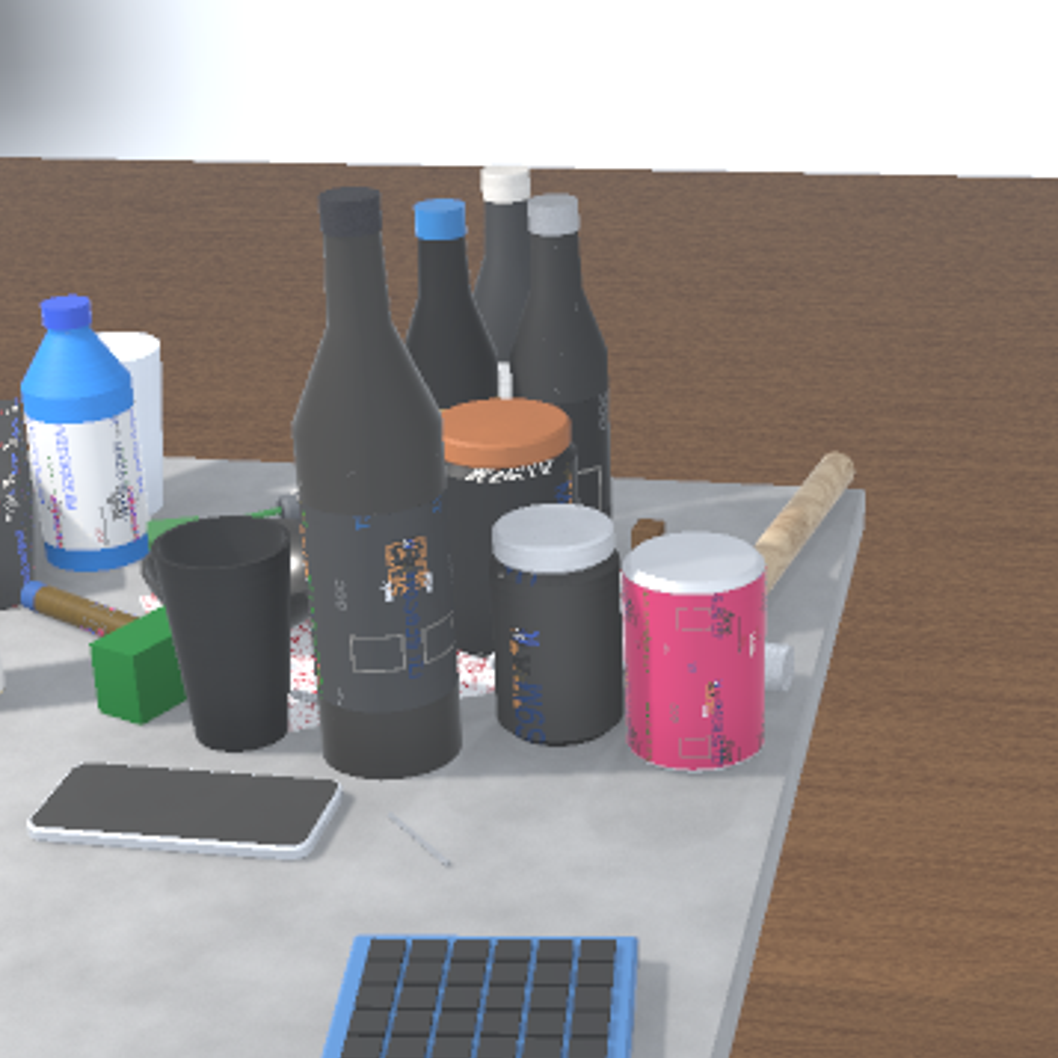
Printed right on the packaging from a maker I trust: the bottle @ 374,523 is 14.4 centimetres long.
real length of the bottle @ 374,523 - 14.4 centimetres
